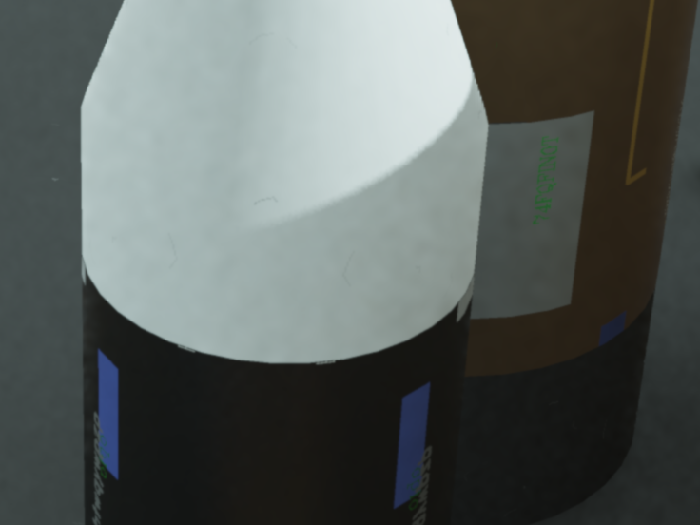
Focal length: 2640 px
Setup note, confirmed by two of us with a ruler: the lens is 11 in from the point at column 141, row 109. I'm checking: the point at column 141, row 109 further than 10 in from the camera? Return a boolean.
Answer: true
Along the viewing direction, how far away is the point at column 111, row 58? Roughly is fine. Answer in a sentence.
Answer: The depth is 11 in.
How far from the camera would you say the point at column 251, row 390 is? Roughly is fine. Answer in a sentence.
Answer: That's 11 in.
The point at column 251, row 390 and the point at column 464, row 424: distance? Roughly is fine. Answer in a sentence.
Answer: It comes to 4 in.
